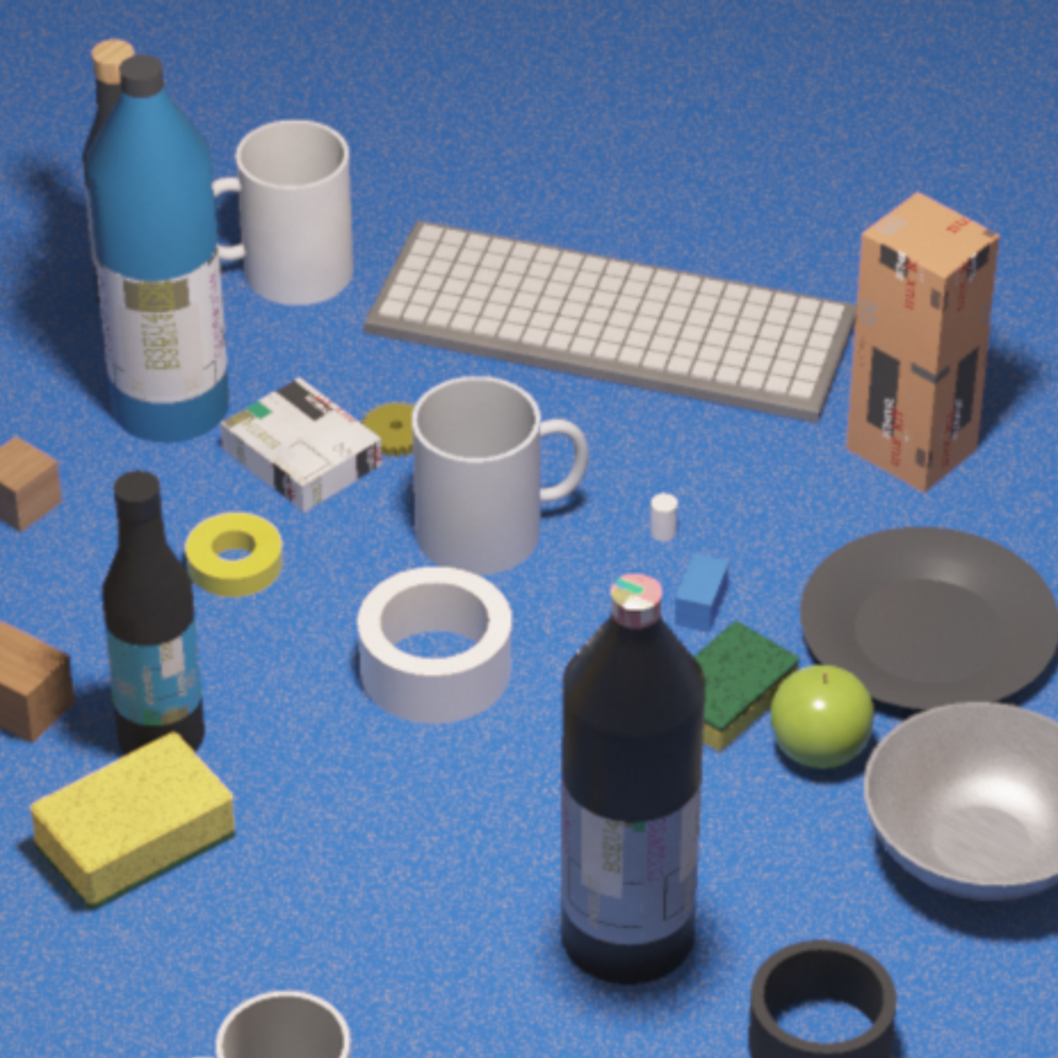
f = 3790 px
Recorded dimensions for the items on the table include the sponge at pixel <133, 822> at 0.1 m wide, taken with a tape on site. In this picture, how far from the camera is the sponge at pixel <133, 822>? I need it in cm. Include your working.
Physical size ≈ 10.0 cm (your figure)
Edge pixels: (106, 766), (160, 874)
Apparent size = √((160 - 106)² + (874 - 766)²) = 121 px
Depth = focal length · physical size / apparent size = 3790 · 10.0 / 121 = 313.2 cm
